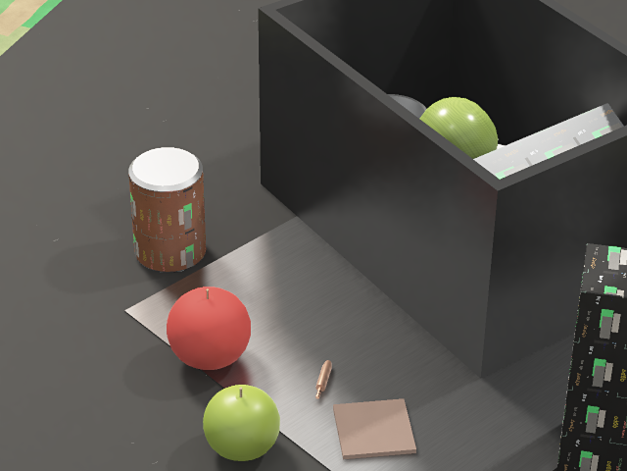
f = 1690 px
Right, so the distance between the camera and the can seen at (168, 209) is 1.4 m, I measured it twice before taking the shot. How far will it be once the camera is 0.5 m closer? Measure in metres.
0.9 m

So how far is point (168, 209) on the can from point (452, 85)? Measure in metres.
around 0.35 m

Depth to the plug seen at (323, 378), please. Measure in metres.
around 1.33 m

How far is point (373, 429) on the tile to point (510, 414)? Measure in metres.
around 0.11 m

